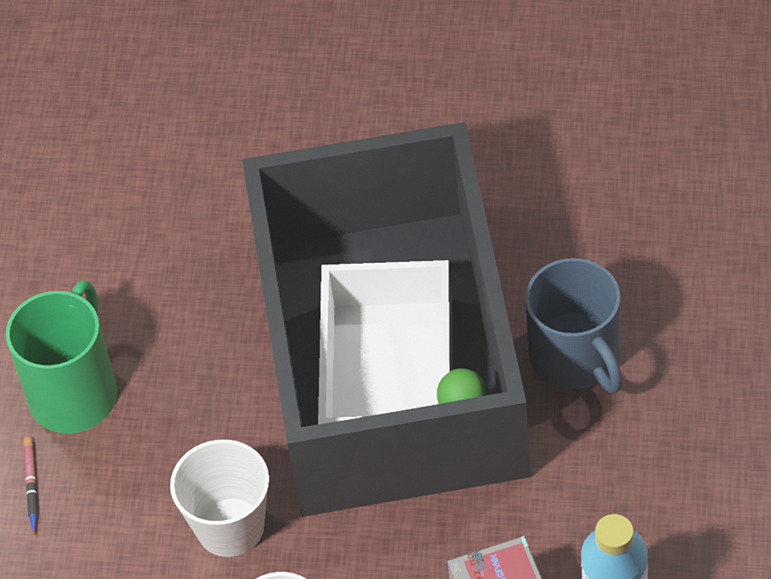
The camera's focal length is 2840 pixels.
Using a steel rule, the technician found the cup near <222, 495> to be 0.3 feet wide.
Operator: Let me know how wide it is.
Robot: 0.3 feet
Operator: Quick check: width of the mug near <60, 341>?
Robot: 0.3 feet
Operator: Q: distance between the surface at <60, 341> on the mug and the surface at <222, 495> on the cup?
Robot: 0.8 feet
